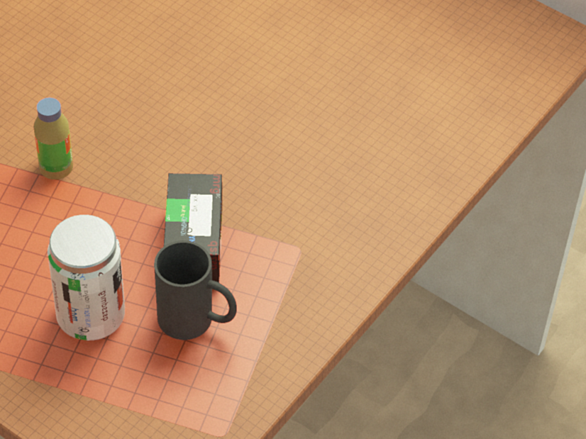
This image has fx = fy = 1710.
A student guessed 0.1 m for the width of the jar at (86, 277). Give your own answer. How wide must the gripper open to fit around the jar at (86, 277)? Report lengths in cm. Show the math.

Distance from the camera ~ 199.9 cm
Edges: (51, 282), (121, 273)
Size in the image = sqrt((121 - 51)**2 + (282 - 273)**2) = 71 px
Actual size = distance from the camera * size in the image / focal length = 199.9 * 71 / 1710 = 8.3 cm
